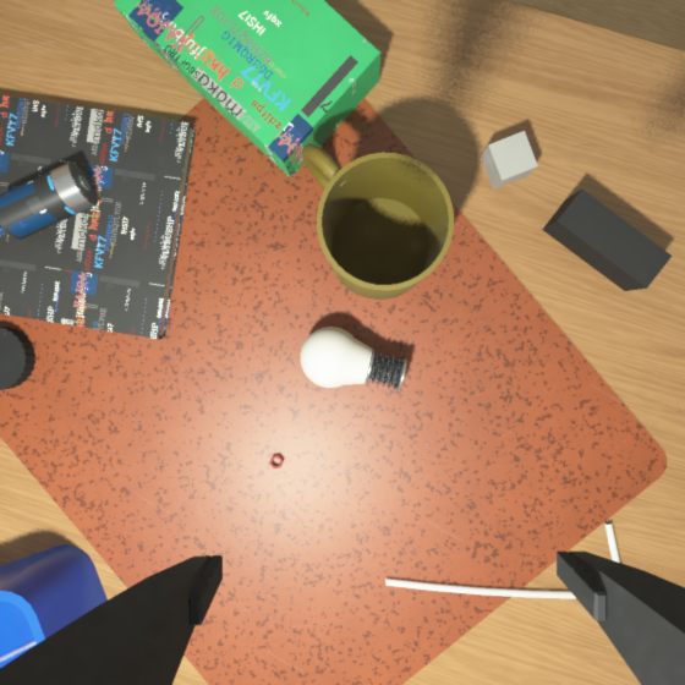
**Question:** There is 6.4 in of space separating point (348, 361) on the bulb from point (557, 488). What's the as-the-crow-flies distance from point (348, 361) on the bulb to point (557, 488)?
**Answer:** I'll go with the given 6.4 in.

